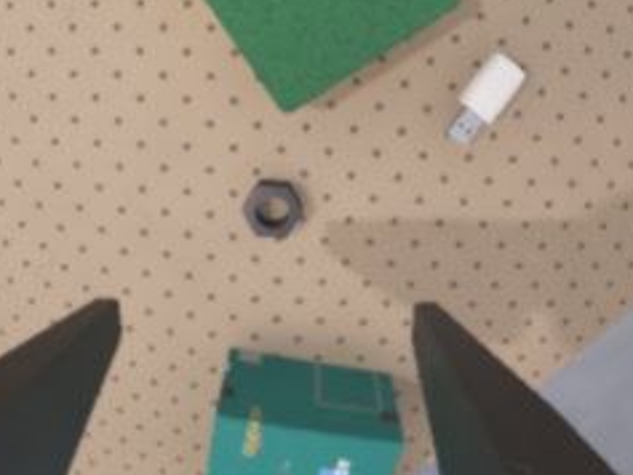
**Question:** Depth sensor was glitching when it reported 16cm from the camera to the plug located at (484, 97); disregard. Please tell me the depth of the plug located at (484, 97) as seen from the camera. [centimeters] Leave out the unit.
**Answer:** 21.4

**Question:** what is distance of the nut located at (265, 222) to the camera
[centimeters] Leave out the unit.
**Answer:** 23.7

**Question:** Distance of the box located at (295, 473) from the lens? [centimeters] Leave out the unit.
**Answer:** 22.8

